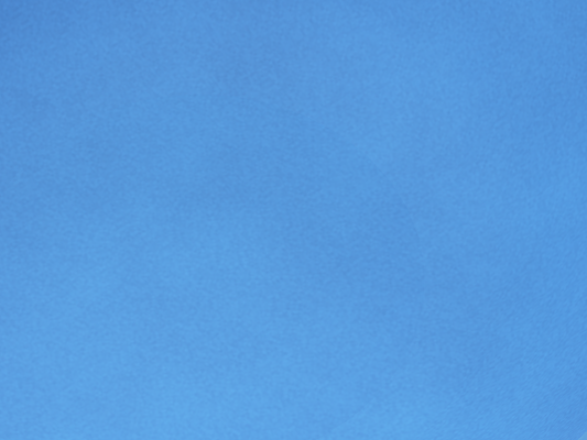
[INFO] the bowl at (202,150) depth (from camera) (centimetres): 91
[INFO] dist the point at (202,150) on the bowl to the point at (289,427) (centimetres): 5
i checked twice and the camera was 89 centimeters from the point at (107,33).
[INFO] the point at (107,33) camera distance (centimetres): 89
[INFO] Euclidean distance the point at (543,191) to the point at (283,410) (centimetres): 5
